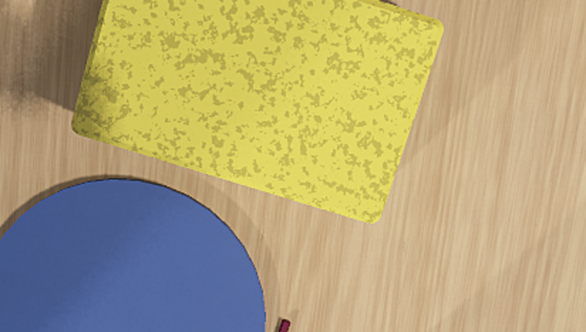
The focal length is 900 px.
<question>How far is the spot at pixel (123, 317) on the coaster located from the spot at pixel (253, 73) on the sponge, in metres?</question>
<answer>About 0.101 m, straight-line.</answer>
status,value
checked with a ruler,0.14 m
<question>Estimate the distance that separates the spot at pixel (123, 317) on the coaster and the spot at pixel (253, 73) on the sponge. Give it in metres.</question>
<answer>0.14 m</answer>
